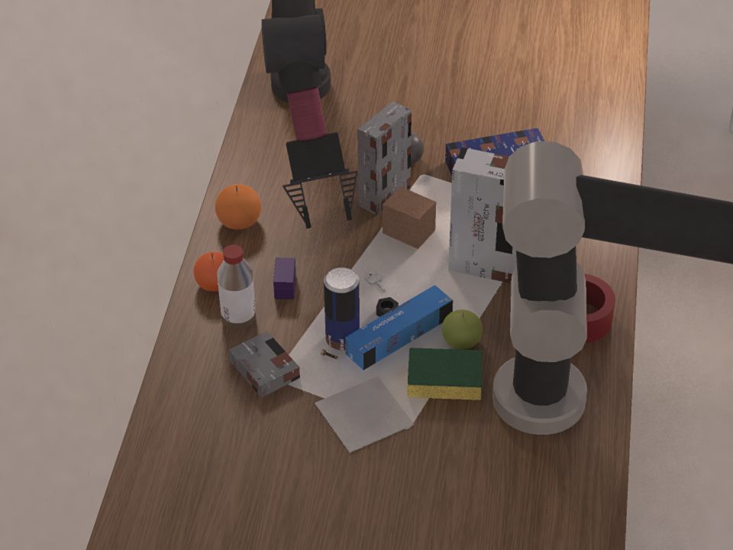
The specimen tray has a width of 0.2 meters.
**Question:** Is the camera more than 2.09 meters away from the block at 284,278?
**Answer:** yes

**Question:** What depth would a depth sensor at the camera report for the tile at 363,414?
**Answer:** 2.39 meters

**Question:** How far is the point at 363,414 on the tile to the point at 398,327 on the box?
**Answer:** 0.16 meters

